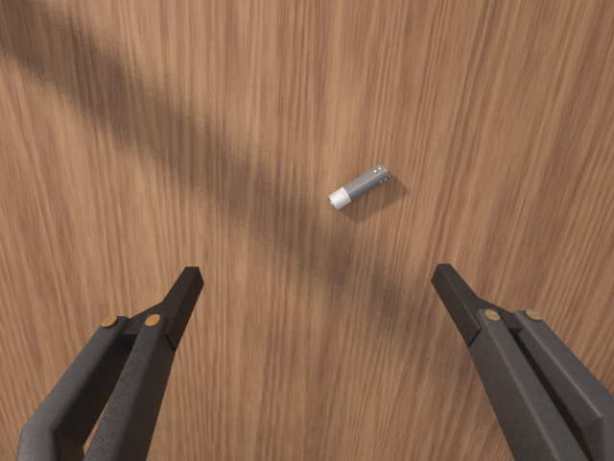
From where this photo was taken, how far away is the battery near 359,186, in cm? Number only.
20.5
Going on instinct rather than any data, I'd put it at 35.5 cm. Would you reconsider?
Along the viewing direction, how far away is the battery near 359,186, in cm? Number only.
20.5
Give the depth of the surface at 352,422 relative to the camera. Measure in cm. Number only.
28.7
